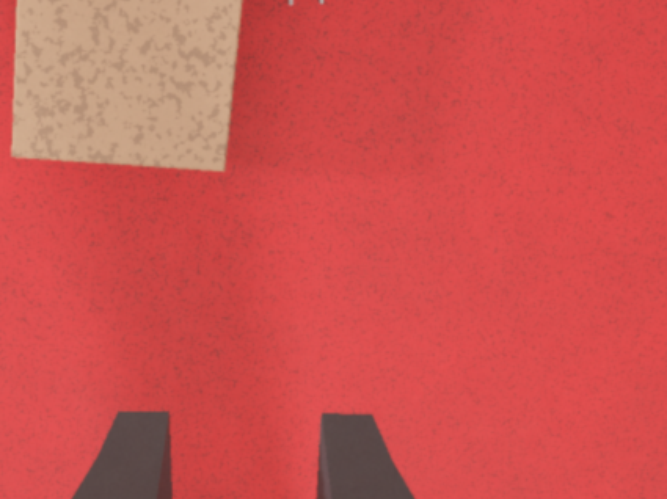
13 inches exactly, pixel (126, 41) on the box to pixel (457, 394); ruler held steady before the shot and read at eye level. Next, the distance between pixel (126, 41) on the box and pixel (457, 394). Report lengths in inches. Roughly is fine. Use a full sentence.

A string stretched from pixel (126, 41) on the box to pixel (457, 394) would measure 13 inches.

